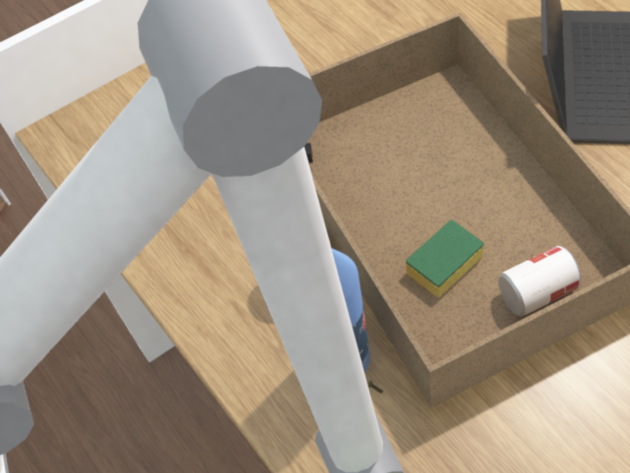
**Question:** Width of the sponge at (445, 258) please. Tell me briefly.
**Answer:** About 0.08 m.

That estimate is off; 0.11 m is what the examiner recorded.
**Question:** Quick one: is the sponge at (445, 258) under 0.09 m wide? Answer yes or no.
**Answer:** No.

